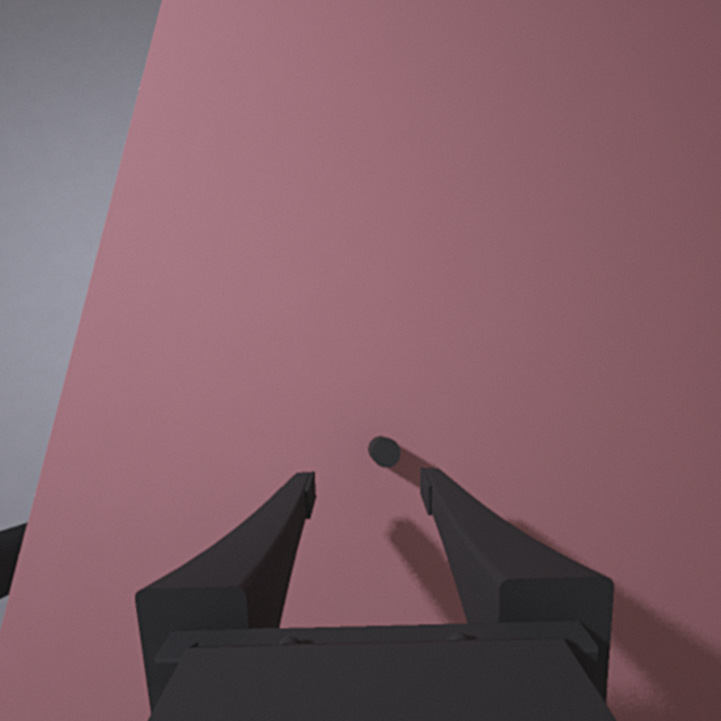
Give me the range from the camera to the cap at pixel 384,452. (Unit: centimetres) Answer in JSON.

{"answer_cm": 15.7}

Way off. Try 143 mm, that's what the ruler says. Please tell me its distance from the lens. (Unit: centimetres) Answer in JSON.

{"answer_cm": 14.3}

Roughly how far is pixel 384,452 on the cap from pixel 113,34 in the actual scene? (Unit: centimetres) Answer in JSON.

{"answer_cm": 202.1}

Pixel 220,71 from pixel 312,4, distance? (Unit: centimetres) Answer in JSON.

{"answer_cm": 11}

